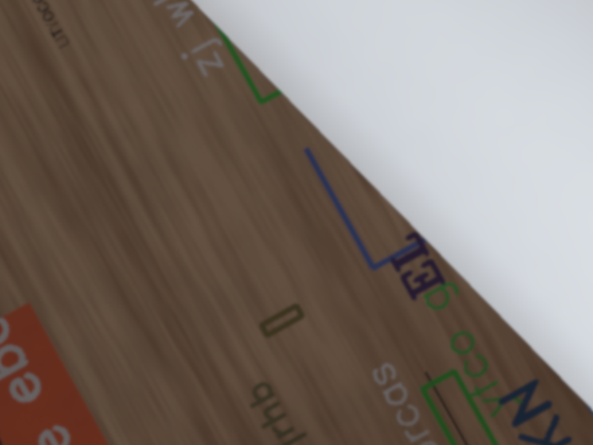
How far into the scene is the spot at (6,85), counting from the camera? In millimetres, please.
1739
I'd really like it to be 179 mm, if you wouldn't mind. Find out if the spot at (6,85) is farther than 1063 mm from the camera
yes
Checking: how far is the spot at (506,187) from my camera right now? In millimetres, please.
486
